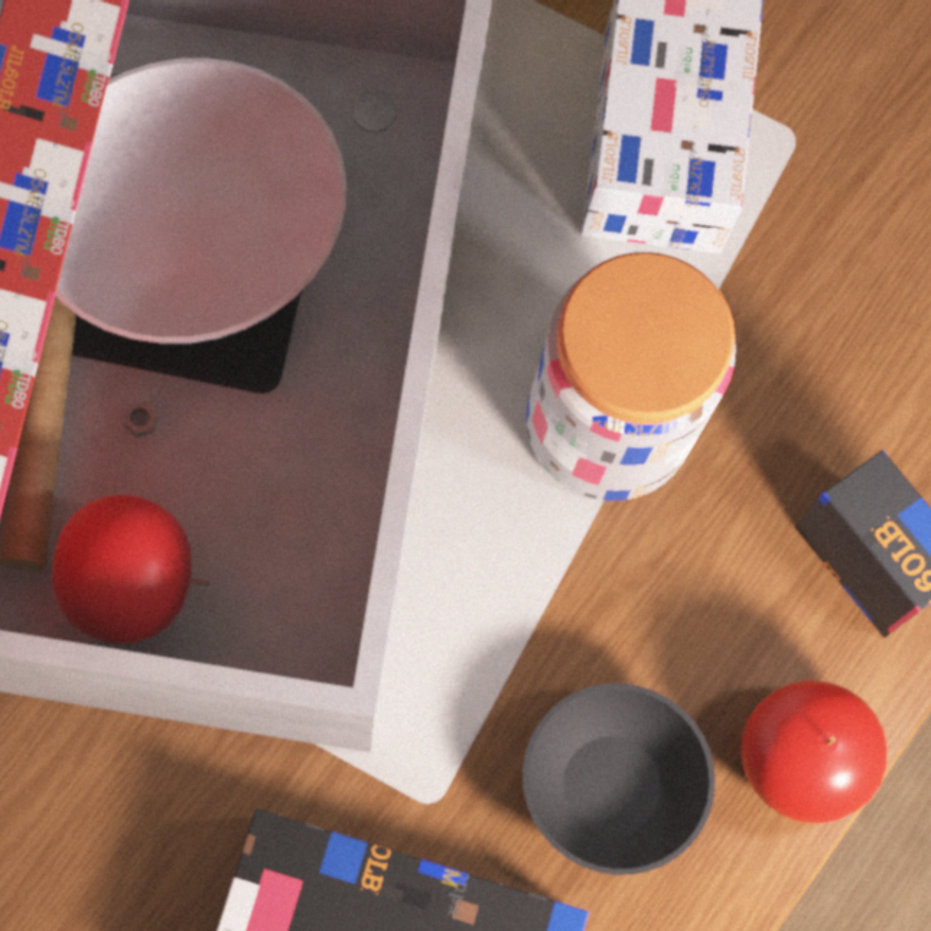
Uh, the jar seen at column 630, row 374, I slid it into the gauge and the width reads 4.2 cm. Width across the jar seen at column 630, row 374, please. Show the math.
Physical size = 4.2 cm (your figure)
Answer: 4.2 cm
